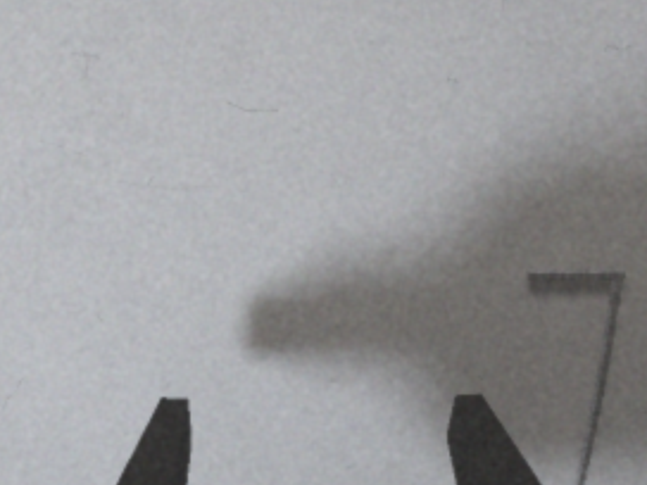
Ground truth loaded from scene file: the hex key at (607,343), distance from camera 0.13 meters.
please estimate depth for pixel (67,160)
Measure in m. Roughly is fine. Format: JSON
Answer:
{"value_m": 0.13}
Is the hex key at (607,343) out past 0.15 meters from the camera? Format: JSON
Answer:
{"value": false}
